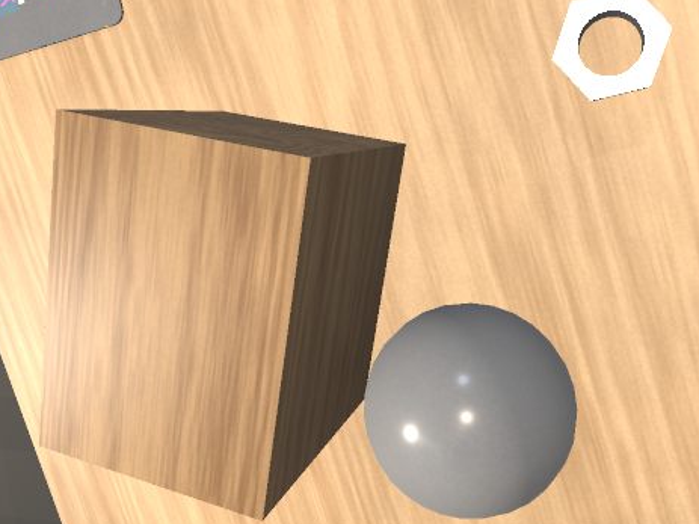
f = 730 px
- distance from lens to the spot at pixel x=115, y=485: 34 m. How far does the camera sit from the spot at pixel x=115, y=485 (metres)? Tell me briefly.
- 34 m can't be right. It looks like about 0.21 m.
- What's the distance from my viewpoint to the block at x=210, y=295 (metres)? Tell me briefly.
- About 0.121 m.
